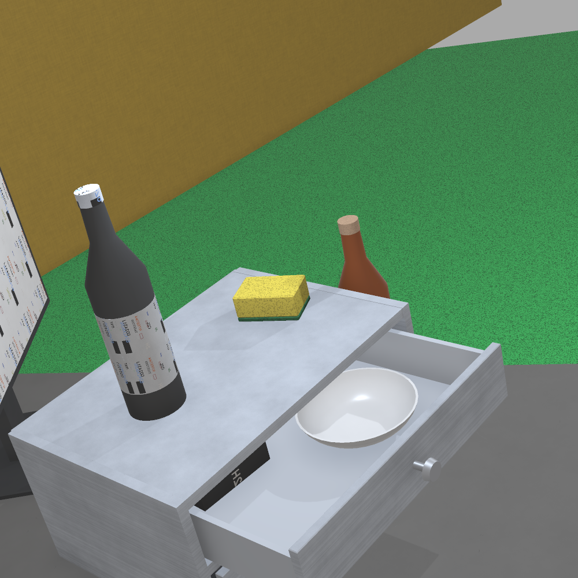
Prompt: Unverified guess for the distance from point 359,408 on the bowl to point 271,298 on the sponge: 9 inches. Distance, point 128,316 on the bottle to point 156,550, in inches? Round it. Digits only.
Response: 11

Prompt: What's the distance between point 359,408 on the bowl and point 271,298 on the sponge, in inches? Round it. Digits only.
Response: 8

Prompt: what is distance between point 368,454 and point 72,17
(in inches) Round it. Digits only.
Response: 125

